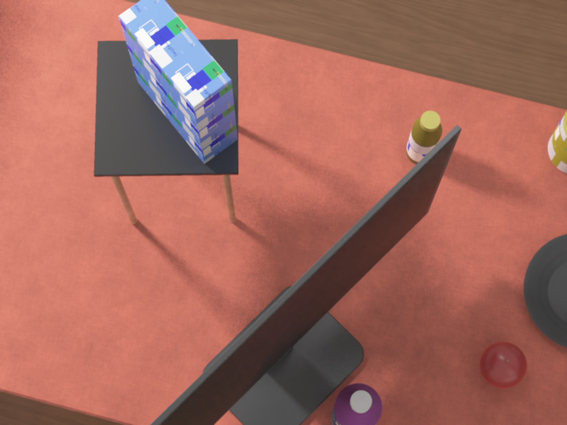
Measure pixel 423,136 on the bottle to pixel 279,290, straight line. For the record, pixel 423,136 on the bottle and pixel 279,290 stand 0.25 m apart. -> 0.25 m
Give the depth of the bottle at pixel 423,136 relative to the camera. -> around 1.46 m
